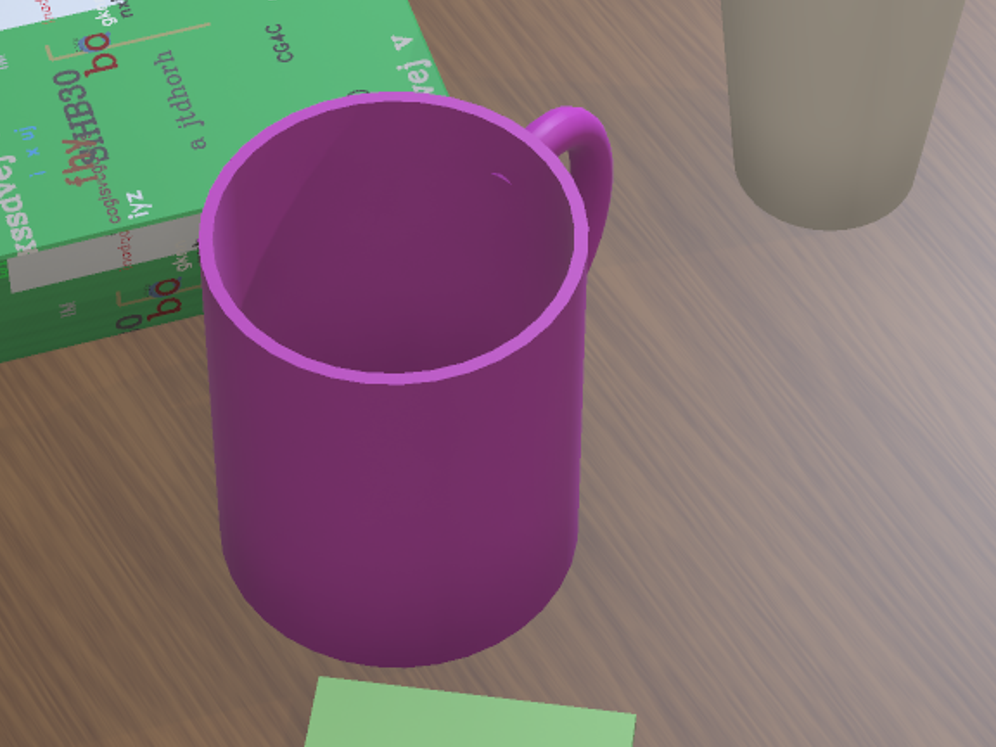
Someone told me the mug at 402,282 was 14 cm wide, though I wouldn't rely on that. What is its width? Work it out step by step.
Distance from the camera ≈ 90.5 cm
Edge pixels: (207, 361), (581, 397)
Apparent span = √((581 − 207)² + (397 − 361)²) = 376 px
Focal length ≈ 4160 px
True span = distance from the camera × apparent span ÷ focal length = 90.5 × 376 ÷ 4160 = 8.2 cm
